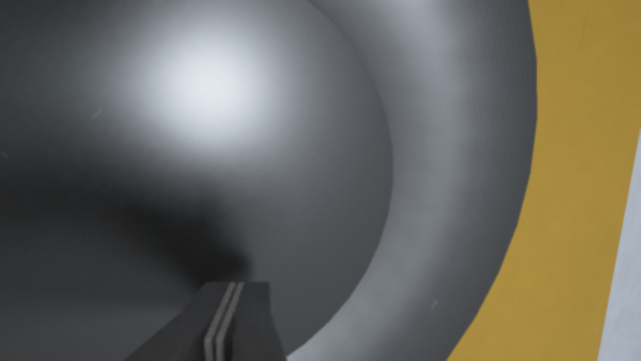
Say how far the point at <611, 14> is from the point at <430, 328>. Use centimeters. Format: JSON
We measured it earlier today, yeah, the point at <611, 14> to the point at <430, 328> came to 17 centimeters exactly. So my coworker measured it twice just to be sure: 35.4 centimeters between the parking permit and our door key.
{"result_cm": 17}

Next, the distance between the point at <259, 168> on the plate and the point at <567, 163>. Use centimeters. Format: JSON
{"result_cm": 16.8}

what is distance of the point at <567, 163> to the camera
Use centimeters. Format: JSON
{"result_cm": 21.3}

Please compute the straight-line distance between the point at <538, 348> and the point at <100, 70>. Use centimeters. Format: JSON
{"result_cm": 28.7}

